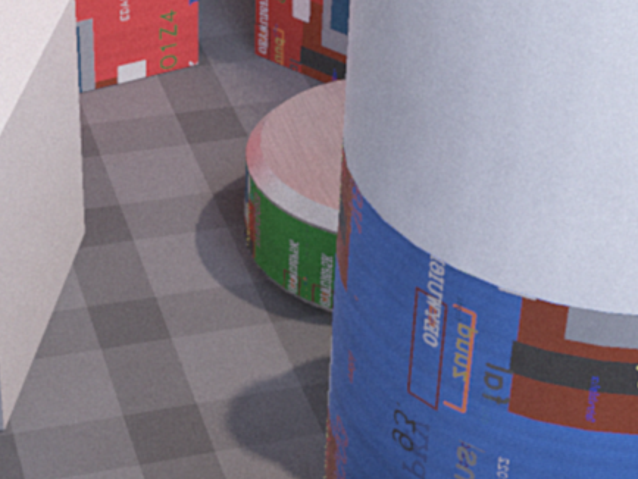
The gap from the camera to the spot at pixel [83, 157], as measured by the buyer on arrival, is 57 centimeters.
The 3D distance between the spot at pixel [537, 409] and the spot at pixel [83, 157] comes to 32 centimeters.
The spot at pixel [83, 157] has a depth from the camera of 57 centimeters.
